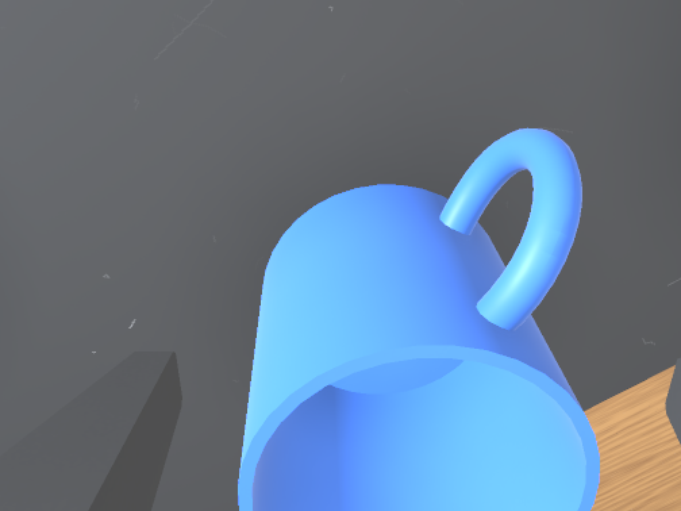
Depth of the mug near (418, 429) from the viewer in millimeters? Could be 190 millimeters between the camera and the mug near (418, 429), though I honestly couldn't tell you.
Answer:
224 millimeters.
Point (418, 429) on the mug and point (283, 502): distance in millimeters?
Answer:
63 millimeters.
